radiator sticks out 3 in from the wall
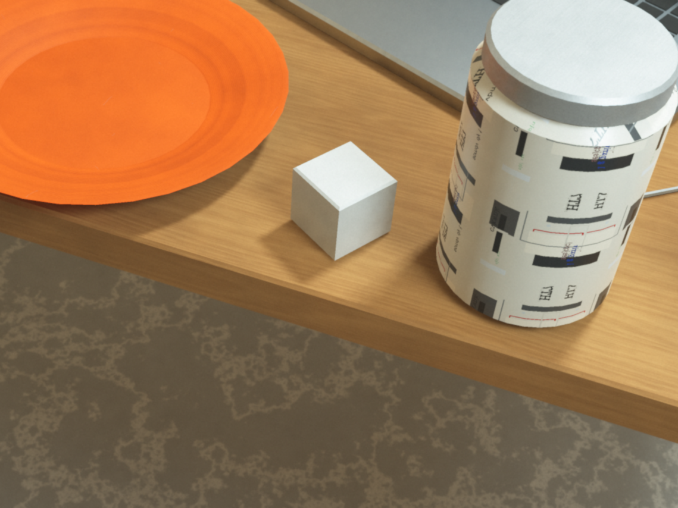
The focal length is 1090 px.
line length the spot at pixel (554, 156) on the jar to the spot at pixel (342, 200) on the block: 5 in
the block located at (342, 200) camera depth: 21 in
